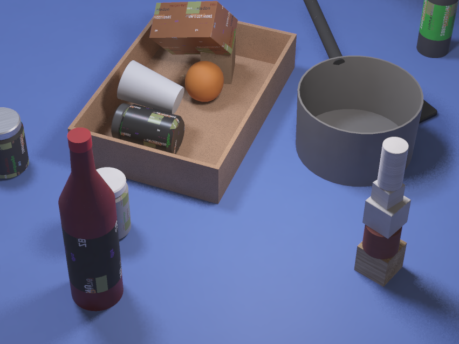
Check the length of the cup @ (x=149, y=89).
0.3 feet

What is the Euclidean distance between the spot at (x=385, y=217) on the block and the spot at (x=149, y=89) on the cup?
1.6 feet

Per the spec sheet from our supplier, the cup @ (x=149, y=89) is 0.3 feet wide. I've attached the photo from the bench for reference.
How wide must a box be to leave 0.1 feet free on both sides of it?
0.5 feet

